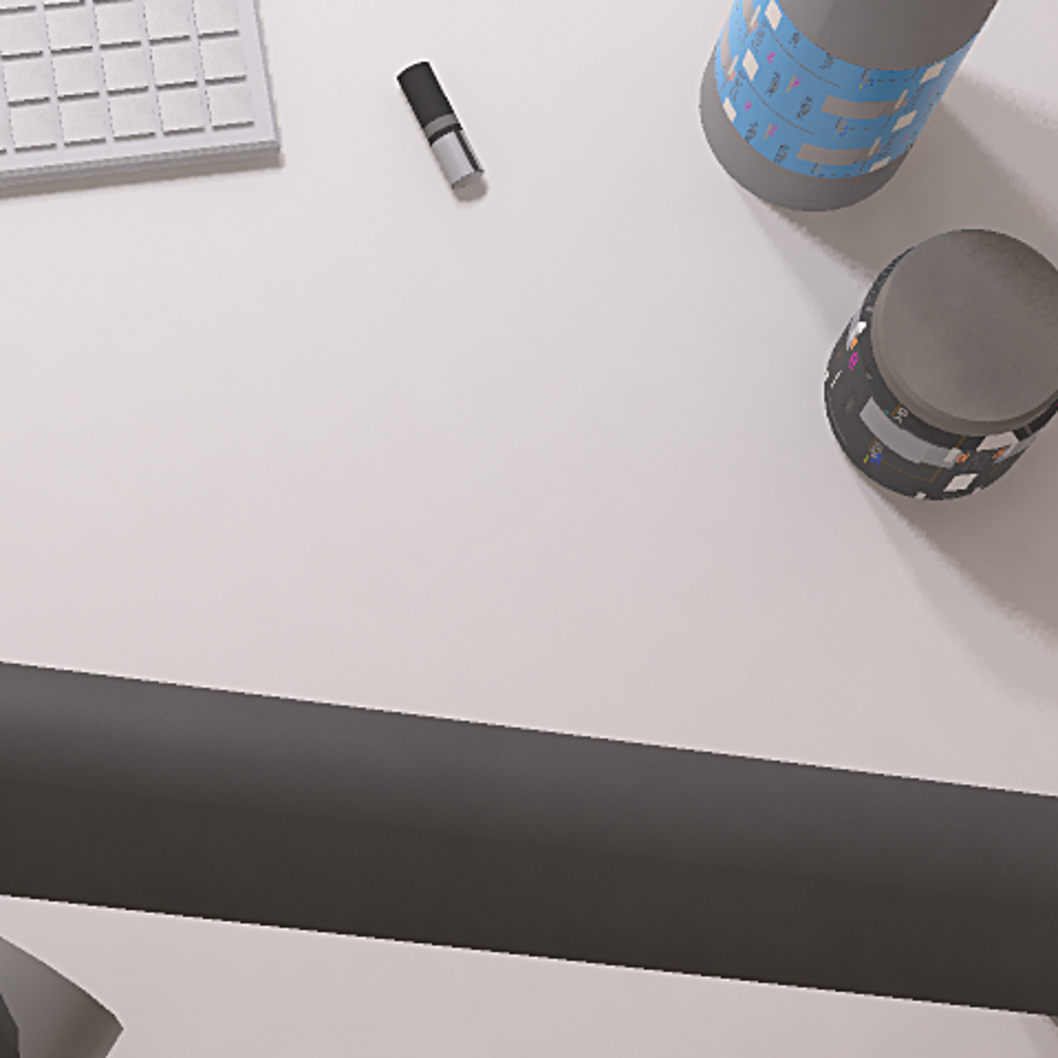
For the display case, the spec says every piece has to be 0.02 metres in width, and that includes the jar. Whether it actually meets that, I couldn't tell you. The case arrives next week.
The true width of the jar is 0.08 metres.
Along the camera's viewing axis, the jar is 1.55 metres out.
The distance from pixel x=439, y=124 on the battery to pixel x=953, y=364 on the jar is 0.23 metres.
